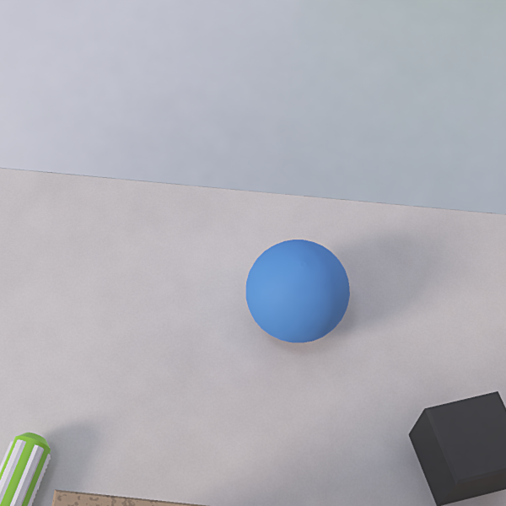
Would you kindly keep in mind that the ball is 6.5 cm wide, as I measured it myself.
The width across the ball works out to 6.5 cm.
